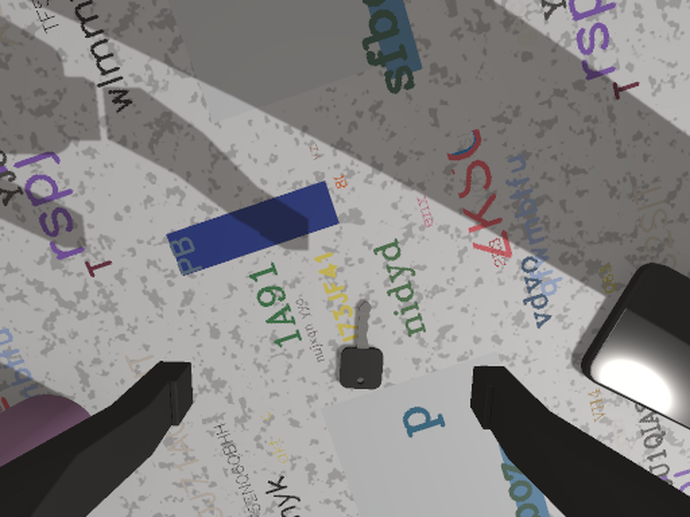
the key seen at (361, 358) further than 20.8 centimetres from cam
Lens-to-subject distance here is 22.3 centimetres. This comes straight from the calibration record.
Yes
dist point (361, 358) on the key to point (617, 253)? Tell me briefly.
A straight line from point (361, 358) on the key to point (617, 253) would be 14.3 centimetres long.
